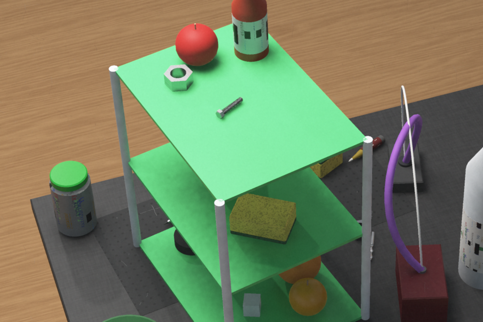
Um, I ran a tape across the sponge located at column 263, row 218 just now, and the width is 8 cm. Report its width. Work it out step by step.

Real span = 8.0 cm (given)
Answer: 8.0 cm
